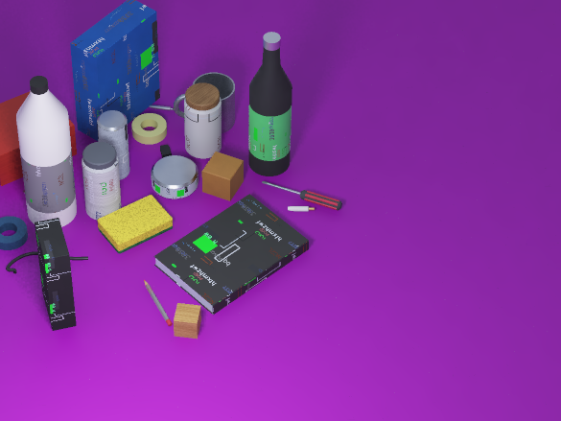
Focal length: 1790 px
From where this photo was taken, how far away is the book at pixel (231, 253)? 3.1 m
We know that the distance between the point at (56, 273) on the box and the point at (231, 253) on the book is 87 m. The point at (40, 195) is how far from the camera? 3.1 m
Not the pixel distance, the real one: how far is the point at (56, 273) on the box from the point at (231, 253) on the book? 87 m can't be right. It looks like about 0.34 m.
